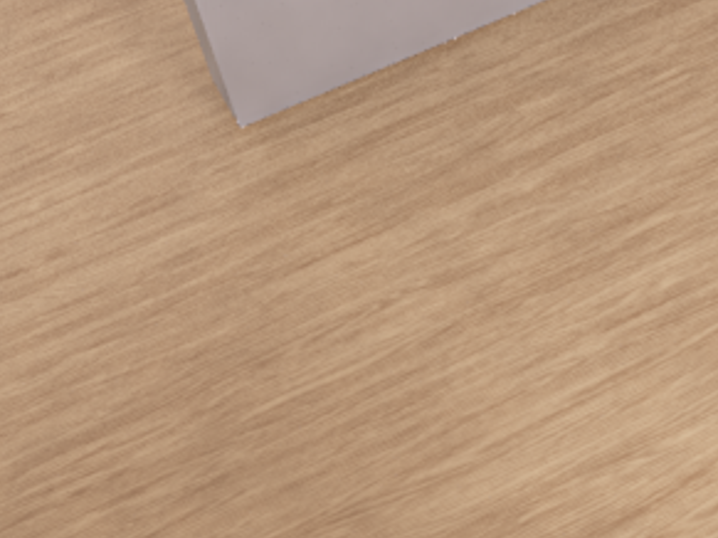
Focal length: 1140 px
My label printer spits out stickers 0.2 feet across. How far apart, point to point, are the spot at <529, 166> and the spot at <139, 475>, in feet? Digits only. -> 2.1
